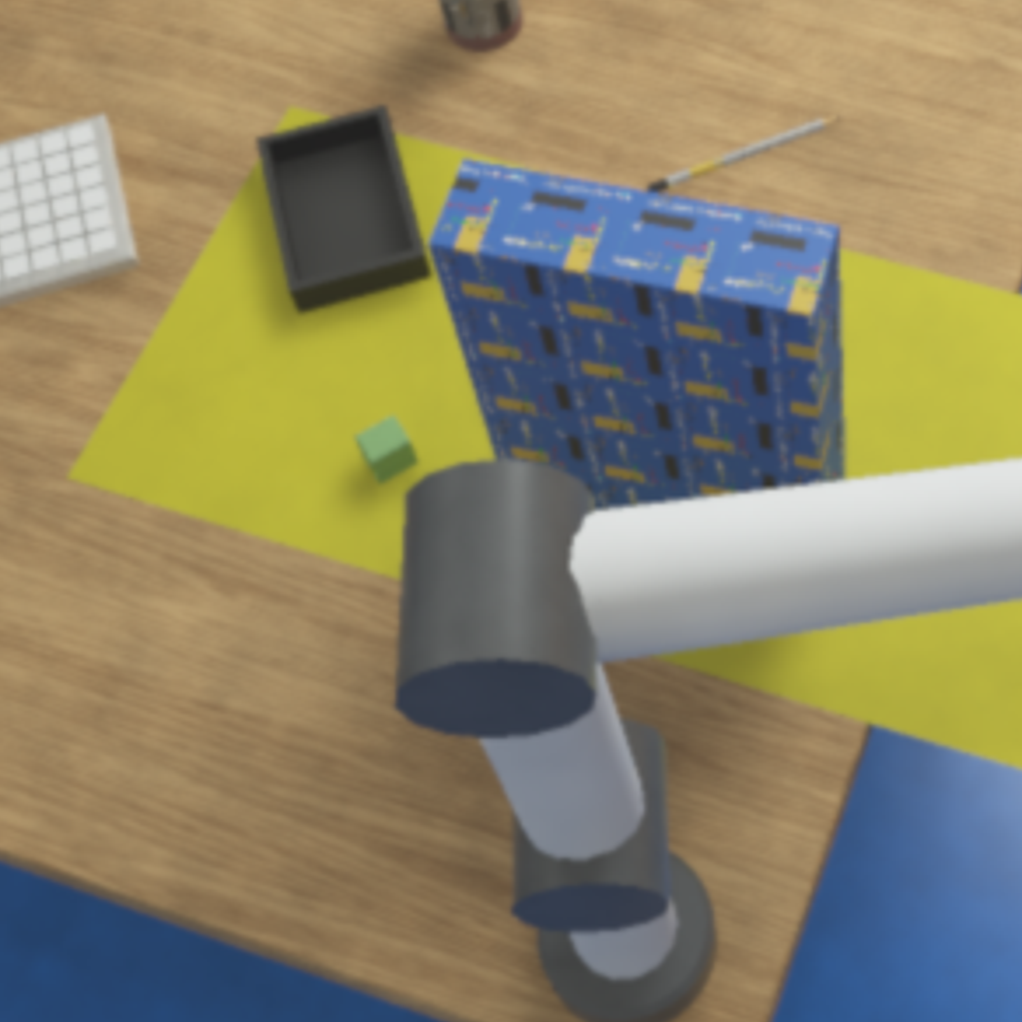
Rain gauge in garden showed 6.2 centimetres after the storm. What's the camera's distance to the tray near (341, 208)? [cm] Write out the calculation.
Actual size ≈ 9.1 cm
Endpoints: (275, 226), (407, 191)
Size in pixels = √((407 − 275)² + (226 − 191)²) = 137 px
Focal length ≈ 2050 px
Distance = focal length × actual size / size in pixels = 2050 × 9.1 / 137 = 136.2 cm
